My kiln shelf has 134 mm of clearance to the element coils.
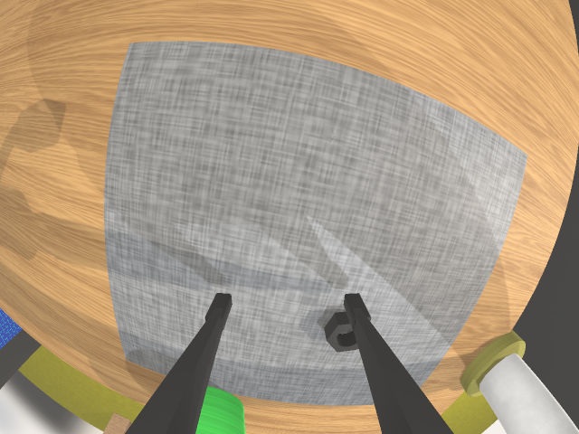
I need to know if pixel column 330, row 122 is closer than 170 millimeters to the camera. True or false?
true
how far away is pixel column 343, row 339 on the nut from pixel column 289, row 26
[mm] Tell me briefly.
They're about 199 millimeters apart.
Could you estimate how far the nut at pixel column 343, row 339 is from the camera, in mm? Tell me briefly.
The nut at pixel column 343, row 339 sits about 153 millimeters away.
